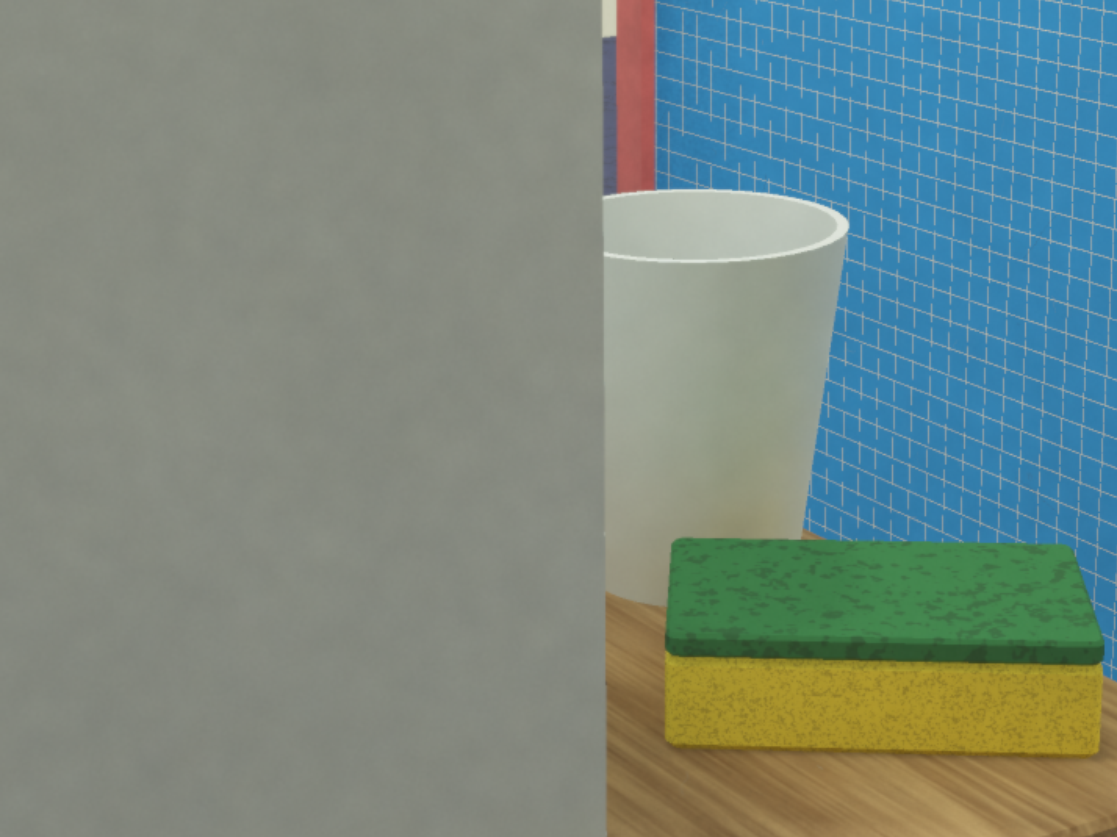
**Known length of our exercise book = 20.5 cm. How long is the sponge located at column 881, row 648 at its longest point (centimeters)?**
About 10.1 cm

